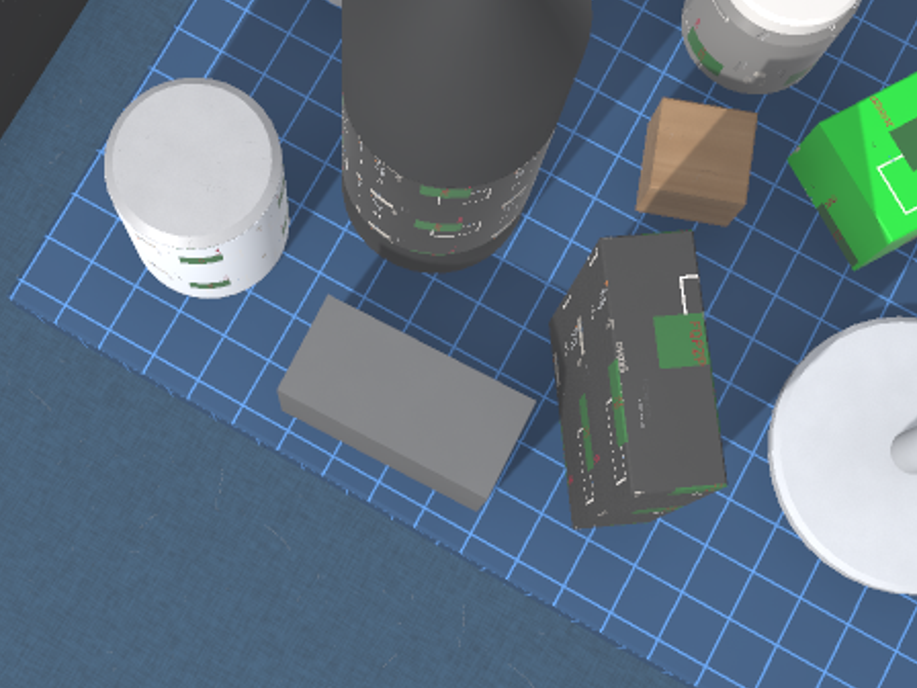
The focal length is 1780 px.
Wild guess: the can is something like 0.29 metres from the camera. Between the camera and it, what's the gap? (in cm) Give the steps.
Physical span ≈ 7.1 cm
Edge pixels: (126, 224), (280, 148)
Apparent span = √((280 − 126)² + (224 − 148)²) = 172 px
Distance = focal length × physical span / apparent span = 1780 × 7.1 / 172 = 73.5 cm
